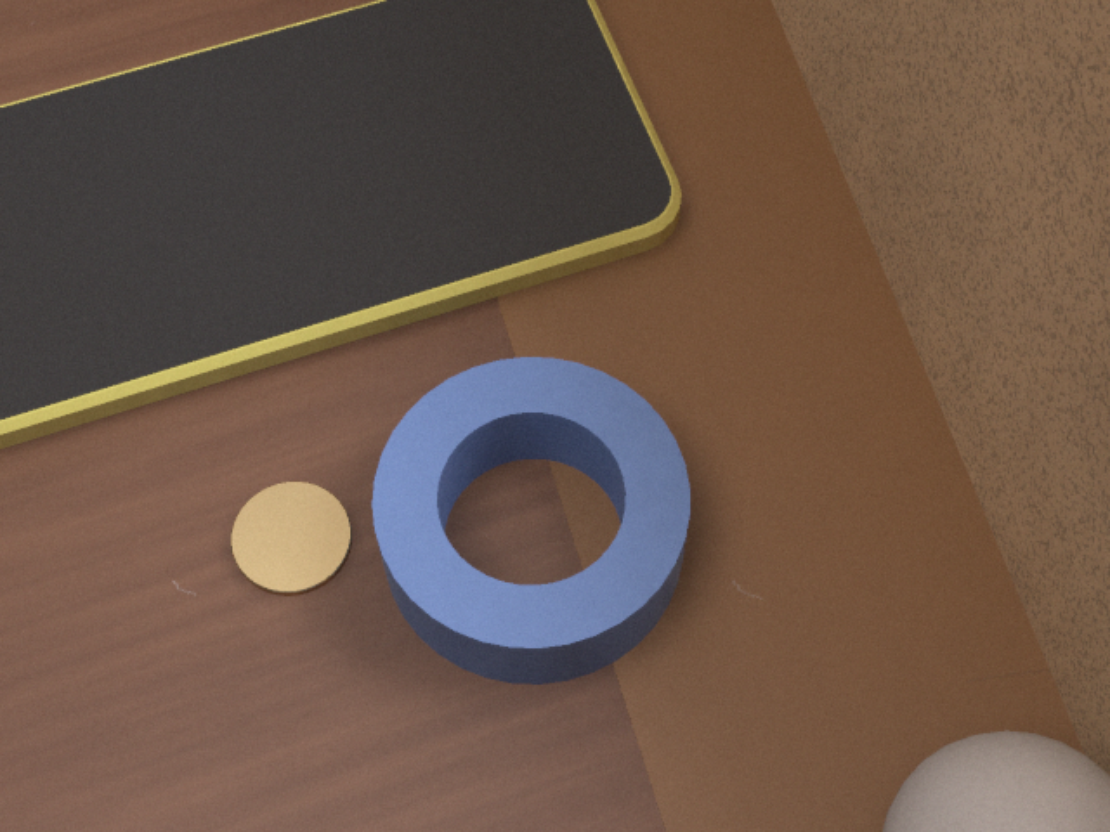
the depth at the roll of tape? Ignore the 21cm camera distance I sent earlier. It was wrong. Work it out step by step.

Real size ≈ 5.3 cm
Endpoints: (373, 520), (687, 520)
Apparent size = 687 − 373 = 314 px
Focal length ≈ 1760 px
Distance = focal length × real size / apparent size = 1760 × 5.3 / 314 = 29.7 cm
